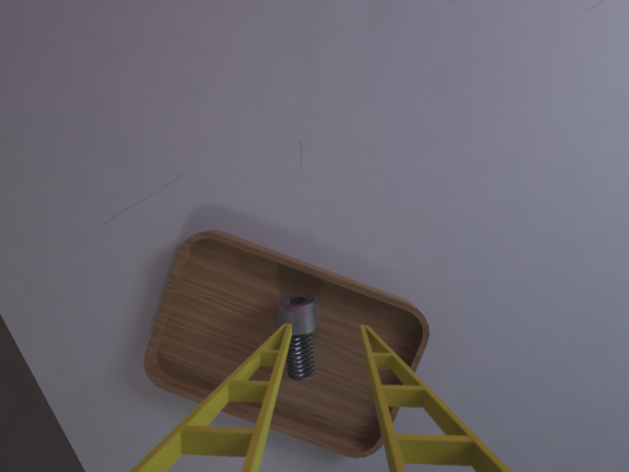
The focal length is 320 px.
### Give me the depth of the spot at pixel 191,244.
About 223 millimeters

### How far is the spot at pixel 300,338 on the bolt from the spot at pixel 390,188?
About 122 millimeters

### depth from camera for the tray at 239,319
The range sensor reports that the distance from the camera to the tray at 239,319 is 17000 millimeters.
Roughly 238 millimeters. The 17000 millimeters figure must have the wrong number or unit.

